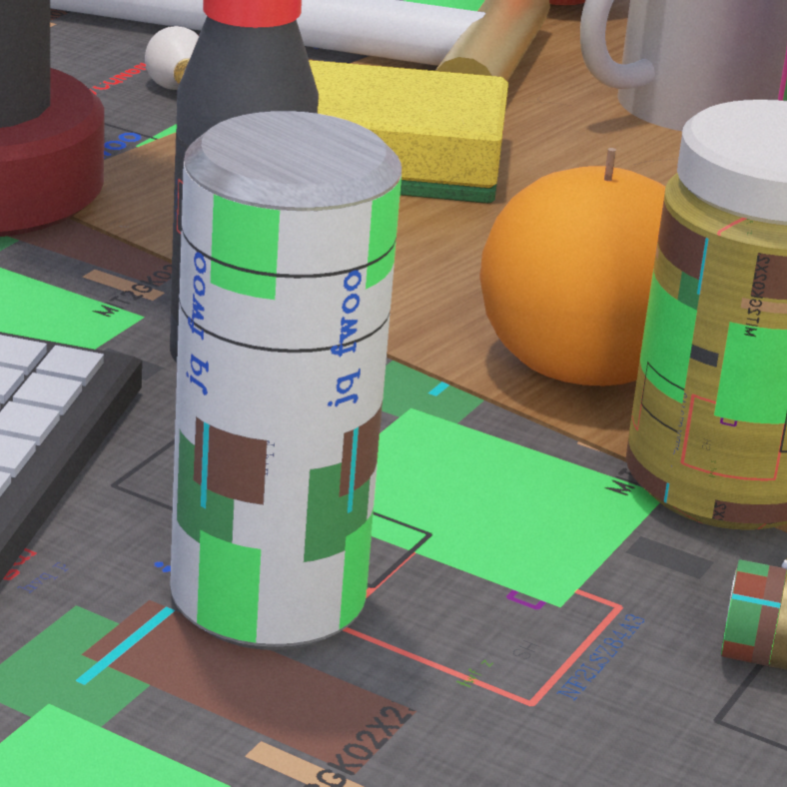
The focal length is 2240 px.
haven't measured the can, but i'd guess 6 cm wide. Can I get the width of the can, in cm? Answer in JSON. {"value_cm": 5}
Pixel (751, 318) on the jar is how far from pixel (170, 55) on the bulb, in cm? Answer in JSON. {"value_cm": 37}
